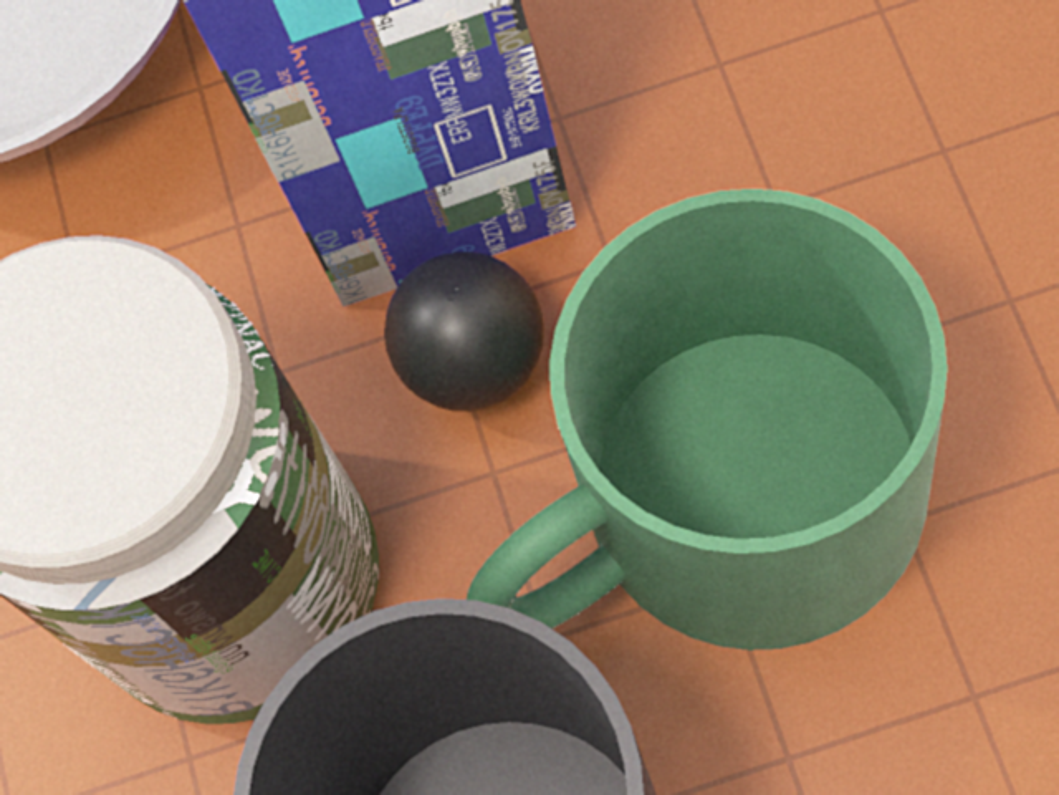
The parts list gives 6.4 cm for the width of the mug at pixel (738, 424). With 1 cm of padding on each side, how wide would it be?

8.4 cm

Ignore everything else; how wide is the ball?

2.8 cm

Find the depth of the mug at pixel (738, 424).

35.8 cm

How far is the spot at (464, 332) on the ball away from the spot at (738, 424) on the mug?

5.3 cm

